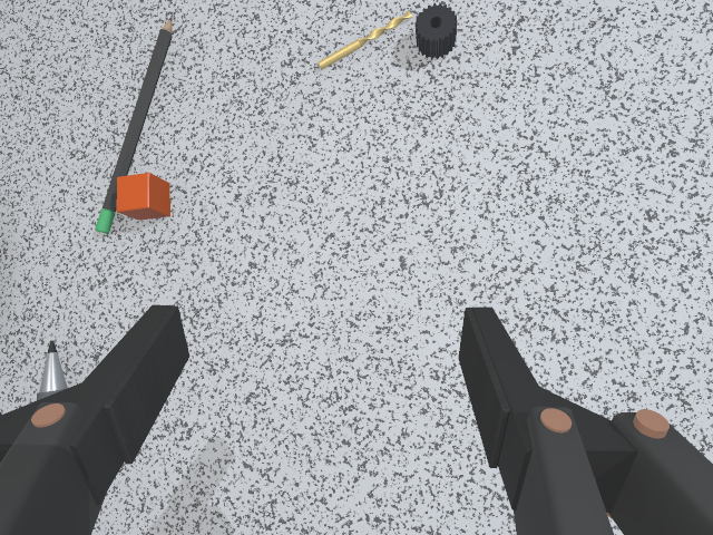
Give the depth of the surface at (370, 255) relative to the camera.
~9.8 in
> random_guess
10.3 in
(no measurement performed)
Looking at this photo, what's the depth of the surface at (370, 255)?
~9.8 in
